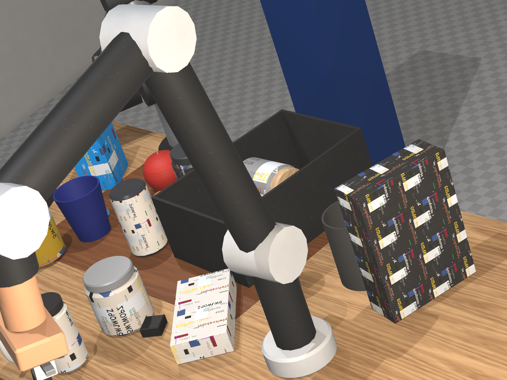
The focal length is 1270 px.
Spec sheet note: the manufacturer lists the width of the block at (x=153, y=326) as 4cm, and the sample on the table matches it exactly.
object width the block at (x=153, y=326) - 4cm
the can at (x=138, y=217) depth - 219cm
